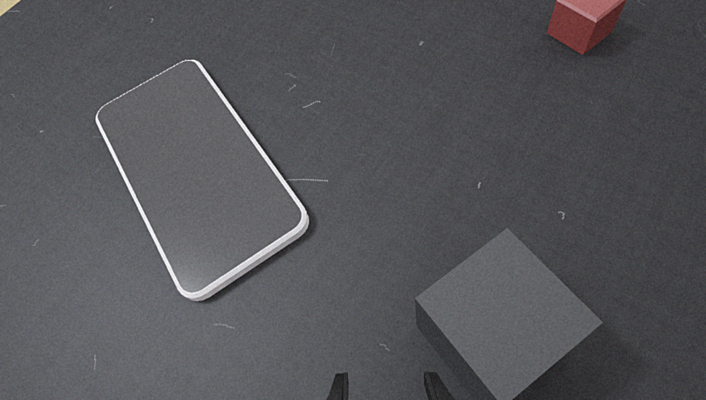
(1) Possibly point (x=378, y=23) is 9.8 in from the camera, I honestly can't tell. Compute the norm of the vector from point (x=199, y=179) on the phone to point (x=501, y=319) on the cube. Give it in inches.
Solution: The distance from point (x=199, y=179) on the phone to point (x=501, y=319) on the cube is 6.5 in.
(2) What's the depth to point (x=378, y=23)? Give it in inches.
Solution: Seen from the camera, point (x=378, y=23) lies at a depth of 11.5 in.
